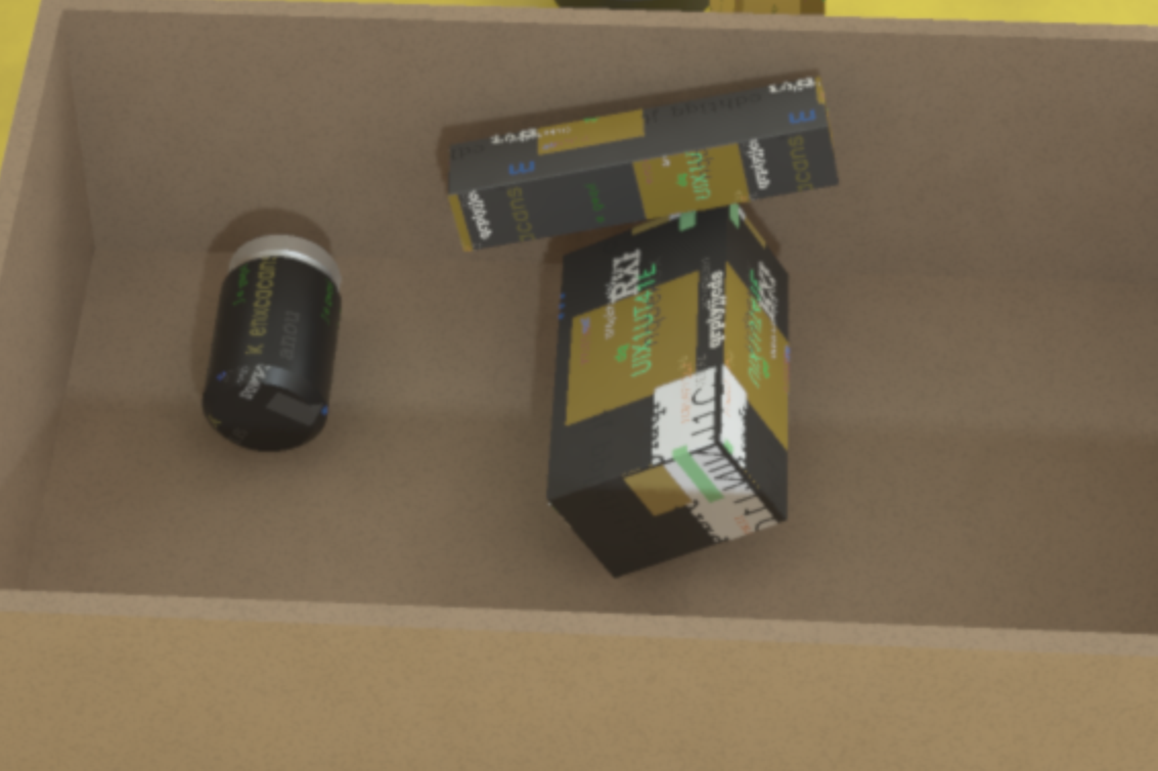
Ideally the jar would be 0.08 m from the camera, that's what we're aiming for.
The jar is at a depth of 1.71 m.
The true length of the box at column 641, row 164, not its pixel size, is 0.19 m.
